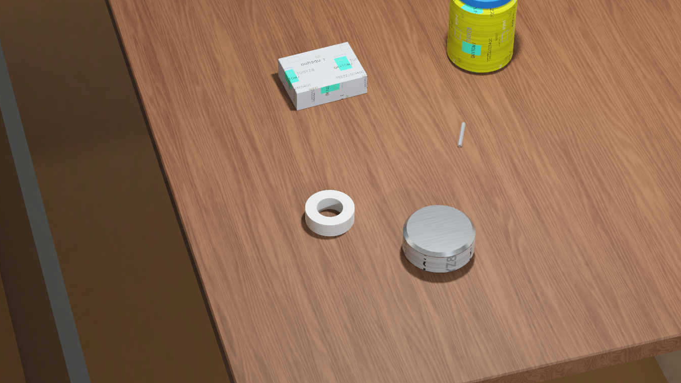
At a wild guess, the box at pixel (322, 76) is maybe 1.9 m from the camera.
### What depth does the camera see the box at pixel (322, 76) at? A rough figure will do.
Approx. 2.5 m

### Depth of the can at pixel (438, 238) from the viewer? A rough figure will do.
Approx. 2.3 m

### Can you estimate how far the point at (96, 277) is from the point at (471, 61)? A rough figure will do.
Approx. 1.2 m

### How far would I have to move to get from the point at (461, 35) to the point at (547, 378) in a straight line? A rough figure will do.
Approx. 0.5 m

